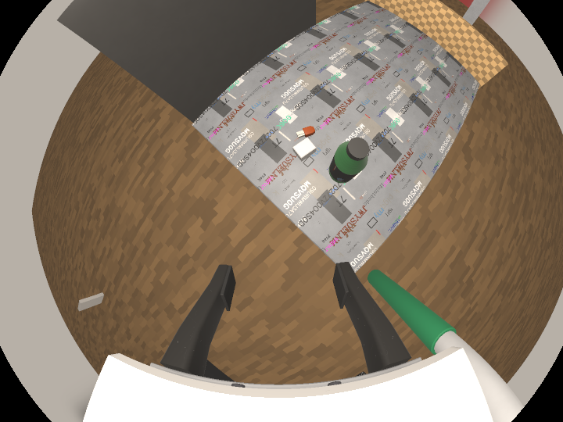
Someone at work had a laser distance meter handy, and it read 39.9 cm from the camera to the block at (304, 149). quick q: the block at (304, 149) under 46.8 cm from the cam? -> Yes.
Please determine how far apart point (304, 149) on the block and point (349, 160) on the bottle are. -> 13.6 cm.
